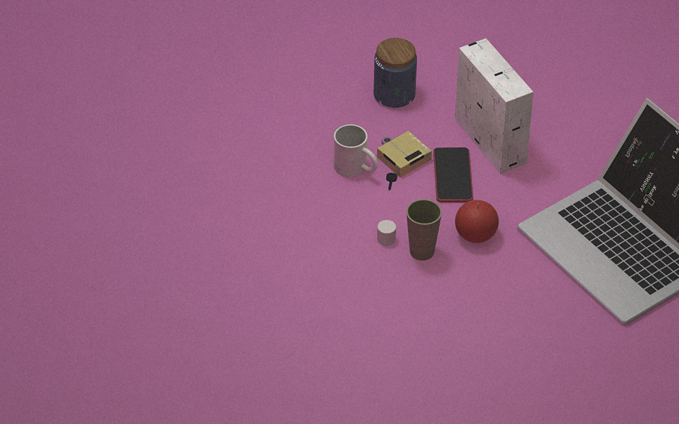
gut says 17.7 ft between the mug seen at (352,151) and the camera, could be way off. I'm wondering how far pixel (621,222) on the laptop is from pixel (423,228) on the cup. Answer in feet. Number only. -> 1.3
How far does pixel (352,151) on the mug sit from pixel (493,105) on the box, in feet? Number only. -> 0.9
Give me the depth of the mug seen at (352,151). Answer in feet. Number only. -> 15
